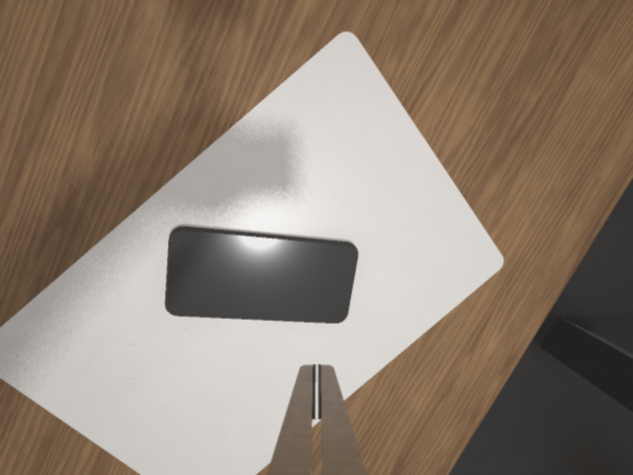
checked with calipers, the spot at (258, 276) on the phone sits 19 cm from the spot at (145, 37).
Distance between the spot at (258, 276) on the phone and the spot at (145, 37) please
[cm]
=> 19 cm
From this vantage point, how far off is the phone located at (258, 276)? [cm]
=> ~31.3 cm
